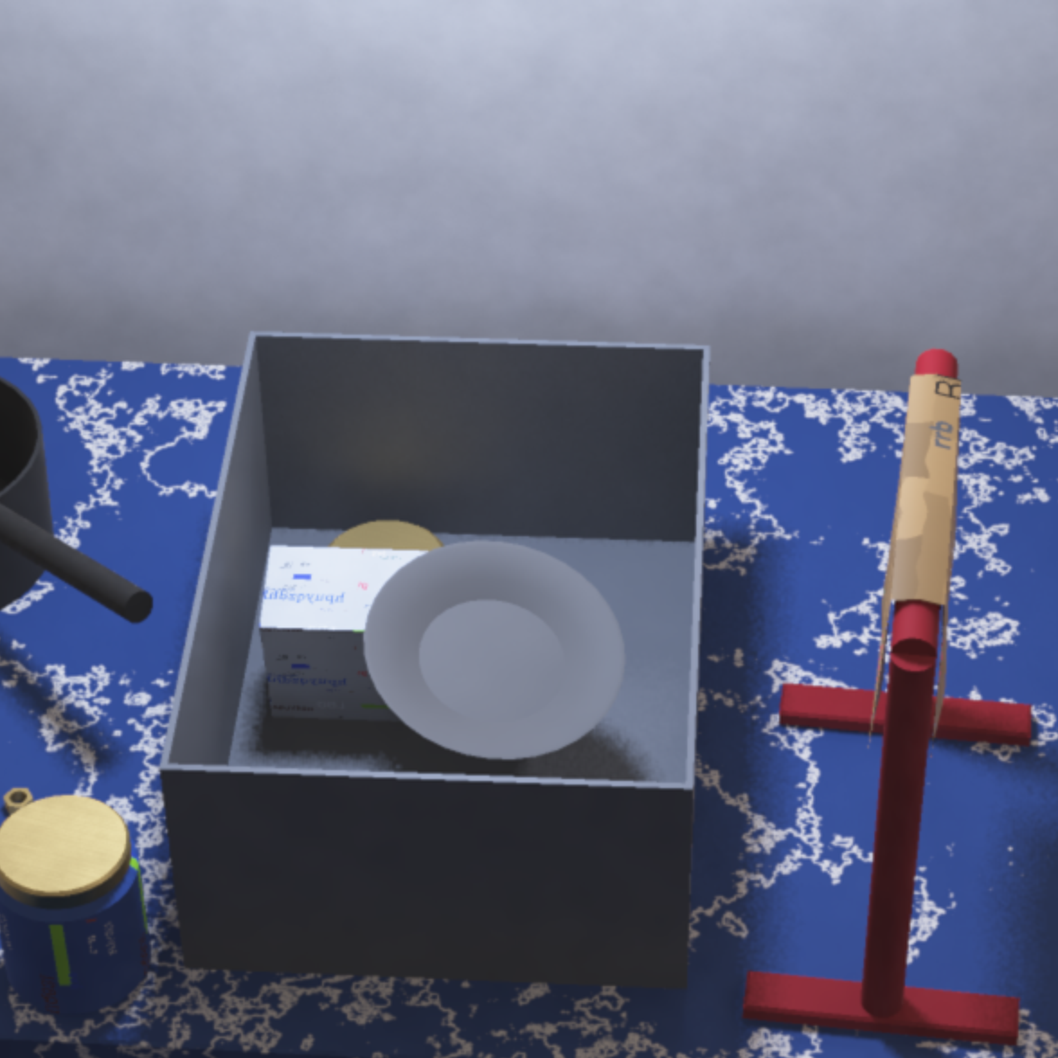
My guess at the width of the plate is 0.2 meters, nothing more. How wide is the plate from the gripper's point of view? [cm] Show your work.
Depth ≈ 199.1 cm
Endpoints: (364, 650), (623, 650)
Size in the image = 623 - 364 = 259 px
Focal length ≈ 3270 px
Physical size = depth * size in the image / focal length = 199.1 * 259 / 3270 = 15.8 cm
